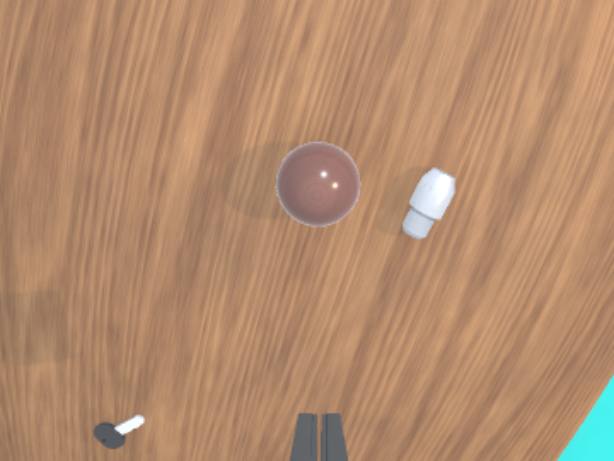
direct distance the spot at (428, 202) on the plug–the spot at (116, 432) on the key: 264 mm
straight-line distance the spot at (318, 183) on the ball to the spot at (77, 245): 155 mm
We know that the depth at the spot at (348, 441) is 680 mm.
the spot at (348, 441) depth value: 680 mm
